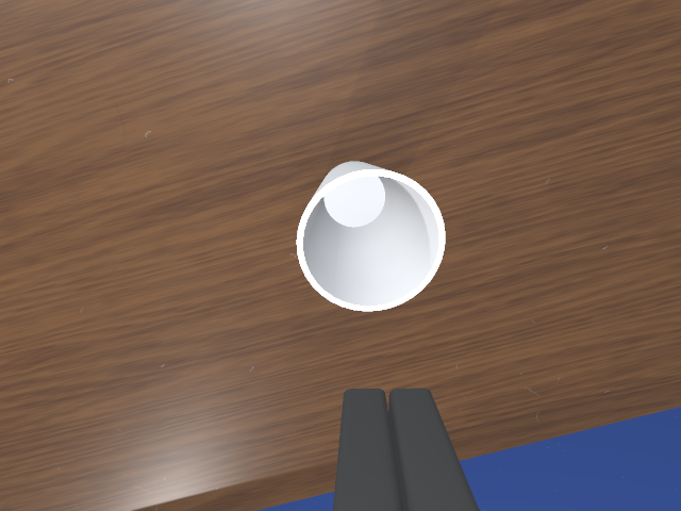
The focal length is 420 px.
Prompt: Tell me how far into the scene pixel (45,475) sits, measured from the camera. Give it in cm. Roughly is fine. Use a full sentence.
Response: Pixel (45,475) sits 37cm from the camera.

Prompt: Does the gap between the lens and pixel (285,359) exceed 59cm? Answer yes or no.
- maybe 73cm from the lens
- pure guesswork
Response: no

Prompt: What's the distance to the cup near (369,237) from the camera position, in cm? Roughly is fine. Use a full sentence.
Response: Relative to the camera, the cup near (369,237) sits at a depth of 28cm.

